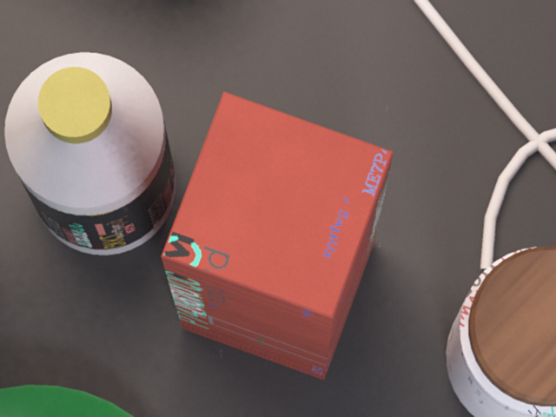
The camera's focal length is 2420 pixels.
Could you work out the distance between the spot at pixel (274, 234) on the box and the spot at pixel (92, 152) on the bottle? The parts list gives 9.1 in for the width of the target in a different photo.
4.2 in
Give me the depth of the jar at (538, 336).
41 in
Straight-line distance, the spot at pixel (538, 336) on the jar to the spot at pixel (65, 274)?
9.8 in
